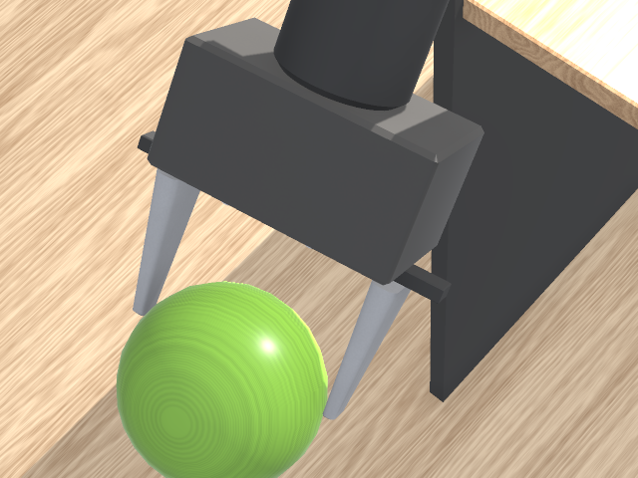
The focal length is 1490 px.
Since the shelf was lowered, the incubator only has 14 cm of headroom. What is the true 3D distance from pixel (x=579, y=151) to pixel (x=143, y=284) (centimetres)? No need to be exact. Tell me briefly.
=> Around 108 cm.
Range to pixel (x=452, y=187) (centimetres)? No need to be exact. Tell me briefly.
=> Roughly 52 cm from the viewpoint.
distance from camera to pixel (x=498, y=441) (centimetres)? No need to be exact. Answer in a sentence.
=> I'd estimate 170 cm.
